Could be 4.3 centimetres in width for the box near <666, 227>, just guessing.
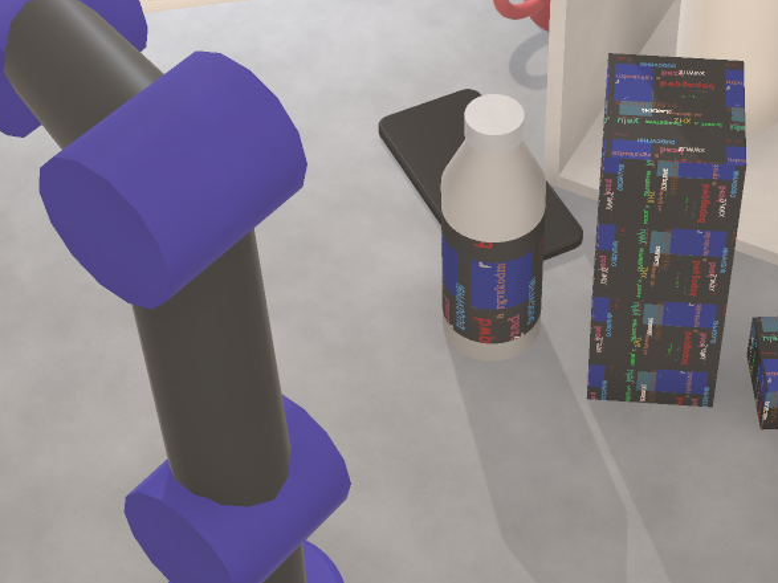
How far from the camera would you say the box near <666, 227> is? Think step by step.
Physical size ≈ 6.8 cm
Opposite edges: (596, 225), (735, 234)
Size in the image = √((735 - 596)² + (234 - 225)²) = 139 px
Focal length ≈ 1940 px
Distance from the camera = focal length × physical size / size in the image = 1940 × 6.8 / 139 = 94.9 cm
